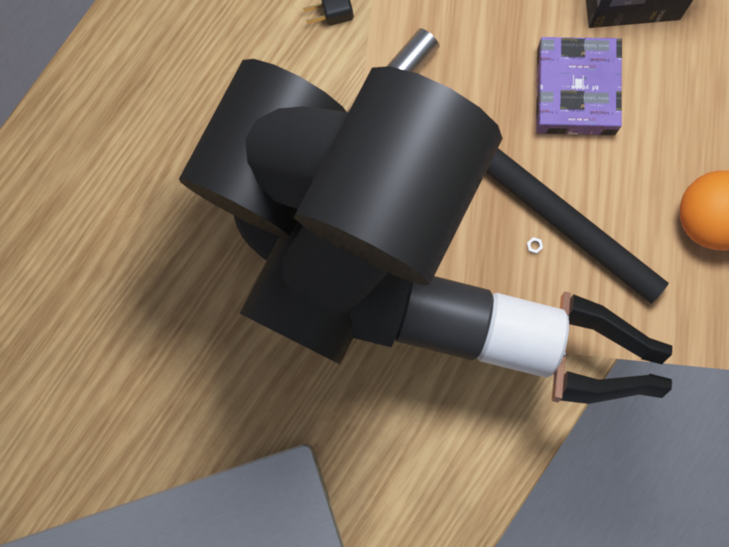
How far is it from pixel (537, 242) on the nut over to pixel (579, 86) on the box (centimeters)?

14.8

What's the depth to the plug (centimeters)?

87.2

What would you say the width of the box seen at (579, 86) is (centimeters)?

7.7

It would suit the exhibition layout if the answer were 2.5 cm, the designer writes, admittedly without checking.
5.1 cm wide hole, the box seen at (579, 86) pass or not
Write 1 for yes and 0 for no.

0

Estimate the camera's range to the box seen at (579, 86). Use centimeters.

84.1

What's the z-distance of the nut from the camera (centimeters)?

84.8

